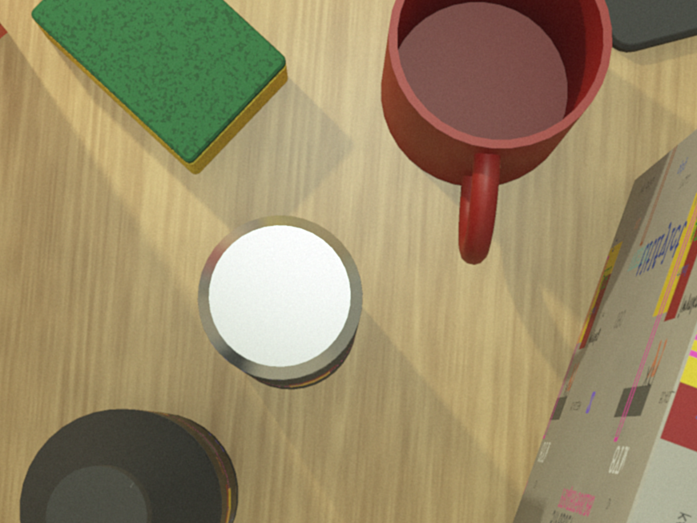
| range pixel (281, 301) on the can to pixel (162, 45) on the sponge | 15.5 cm. |
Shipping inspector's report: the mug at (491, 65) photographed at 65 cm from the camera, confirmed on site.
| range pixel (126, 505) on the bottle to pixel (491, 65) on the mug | 26.5 cm. |
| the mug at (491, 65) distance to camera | 65 cm. |
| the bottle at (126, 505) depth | 47.2 cm. |
